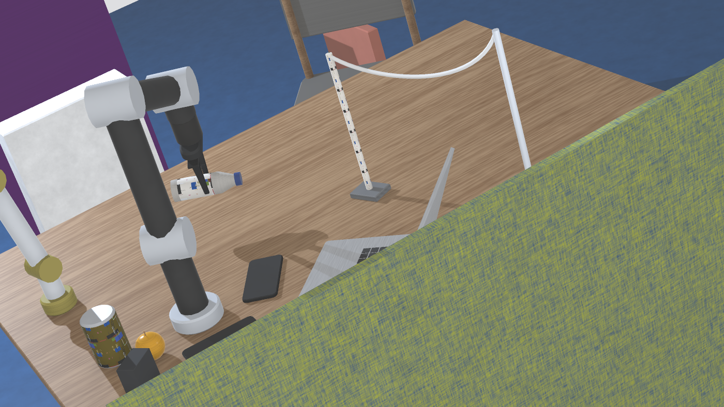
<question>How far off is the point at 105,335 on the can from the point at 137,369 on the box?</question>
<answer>14 centimetres or so.</answer>
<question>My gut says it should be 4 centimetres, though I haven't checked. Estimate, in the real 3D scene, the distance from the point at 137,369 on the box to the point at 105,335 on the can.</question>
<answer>Approximately 14 centimetres.</answer>
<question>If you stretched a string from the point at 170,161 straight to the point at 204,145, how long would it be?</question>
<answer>I get 15 centimetres.</answer>
